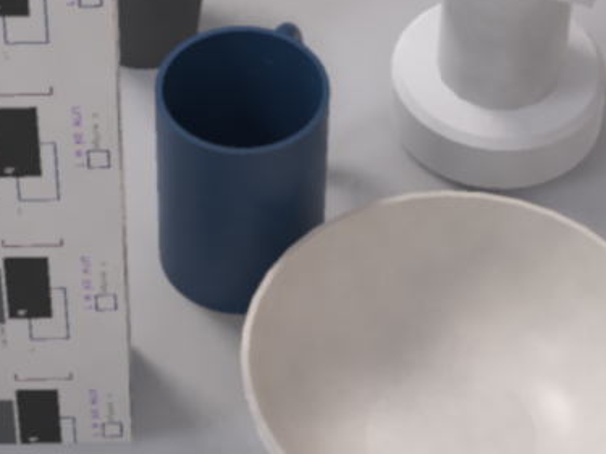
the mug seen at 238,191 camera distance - 117.7 centimeters
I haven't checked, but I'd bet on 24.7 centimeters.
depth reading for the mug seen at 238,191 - 117.7 centimeters
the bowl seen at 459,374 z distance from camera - 121.8 centimeters
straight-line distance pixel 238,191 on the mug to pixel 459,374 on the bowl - 13.3 centimeters
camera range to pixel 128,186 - 129 centimeters
